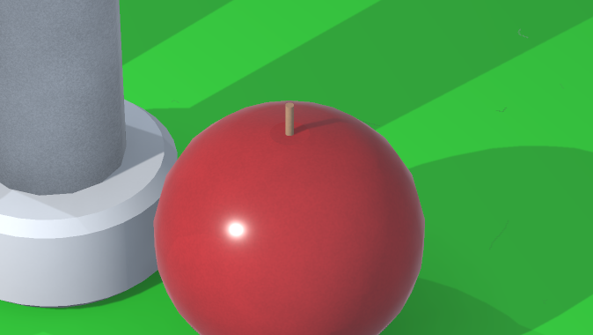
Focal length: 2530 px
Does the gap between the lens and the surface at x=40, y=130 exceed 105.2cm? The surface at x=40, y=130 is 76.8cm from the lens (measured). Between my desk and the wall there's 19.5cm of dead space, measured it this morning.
no

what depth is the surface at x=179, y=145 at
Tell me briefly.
The camera is 86.2cm from the surface at x=179, y=145.

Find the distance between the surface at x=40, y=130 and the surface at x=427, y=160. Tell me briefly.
I get 15cm.

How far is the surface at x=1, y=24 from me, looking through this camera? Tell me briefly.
The depth is 74.8cm.

